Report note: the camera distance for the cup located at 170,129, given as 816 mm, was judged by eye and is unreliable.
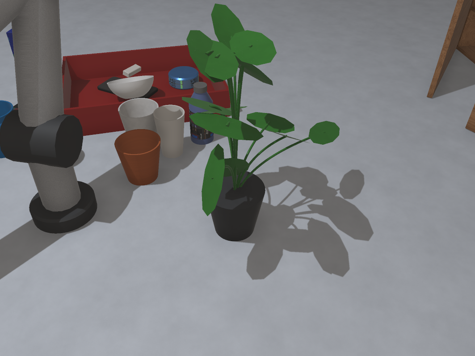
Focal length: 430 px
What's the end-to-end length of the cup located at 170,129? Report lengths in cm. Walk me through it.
Distance ≈ 94.7 cm
Opposite edges: (168, 105), (168, 157)
Span in the image = 157 − 105 = 52 px
Physical span = distance × span in the image / focal length = 94.7 × 52 / 430 = 11.5 cm
